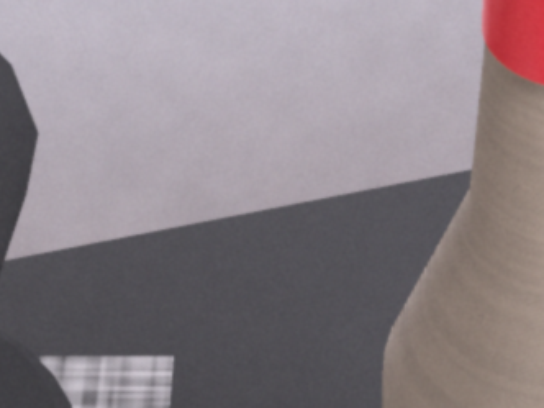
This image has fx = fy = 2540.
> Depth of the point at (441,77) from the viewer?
109.8 centimetres.
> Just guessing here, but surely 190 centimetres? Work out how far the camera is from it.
109.8 centimetres.
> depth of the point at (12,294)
65.7 centimetres.
